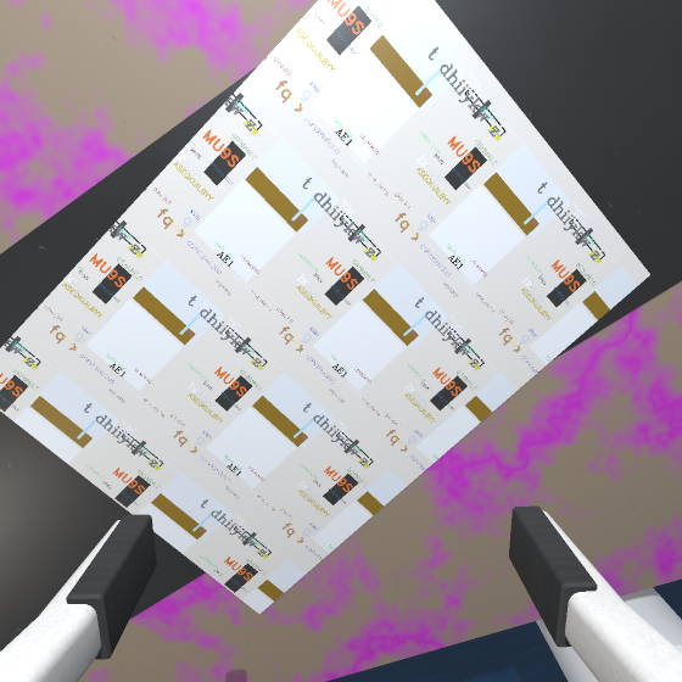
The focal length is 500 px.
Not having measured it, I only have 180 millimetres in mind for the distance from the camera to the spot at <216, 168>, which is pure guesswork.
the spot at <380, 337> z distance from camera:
264 millimetres
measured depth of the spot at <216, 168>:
239 millimetres
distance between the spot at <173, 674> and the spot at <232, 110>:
333 millimetres
